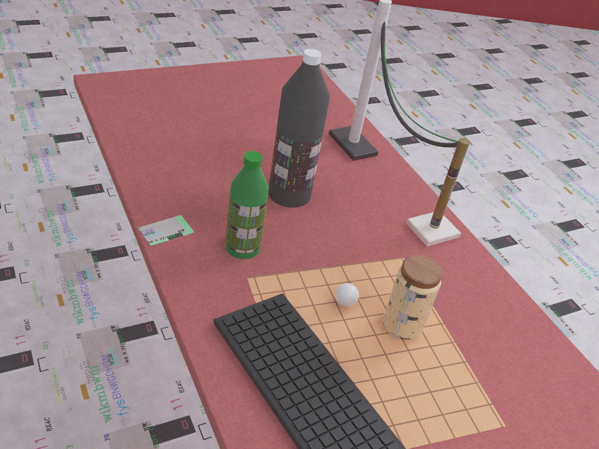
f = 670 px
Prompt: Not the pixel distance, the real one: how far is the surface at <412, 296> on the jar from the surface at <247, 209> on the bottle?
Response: 30.8 centimeters

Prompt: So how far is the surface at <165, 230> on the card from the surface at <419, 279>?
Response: 47.8 centimeters

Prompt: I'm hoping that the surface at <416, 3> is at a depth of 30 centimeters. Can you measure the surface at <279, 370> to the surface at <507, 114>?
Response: 244 centimeters

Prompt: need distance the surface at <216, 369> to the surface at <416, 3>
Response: 340.1 centimeters

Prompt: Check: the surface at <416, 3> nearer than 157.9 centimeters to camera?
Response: no

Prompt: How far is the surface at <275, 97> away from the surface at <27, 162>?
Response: 114.7 centimeters

